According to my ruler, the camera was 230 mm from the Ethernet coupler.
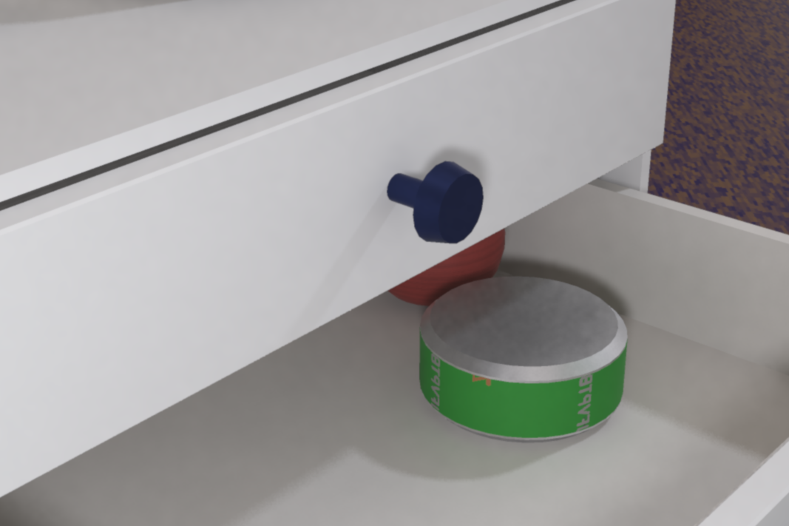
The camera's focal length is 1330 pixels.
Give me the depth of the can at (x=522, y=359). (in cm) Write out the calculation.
Real size ≈ 8.2 cm
Opposite edges: (419, 359), (625, 359)
Size in pixels = 625 - 419 = 206 px
Depth = focal length × real size / size in pixels = 1330 × 8.2 / 206 = 52.9 cm
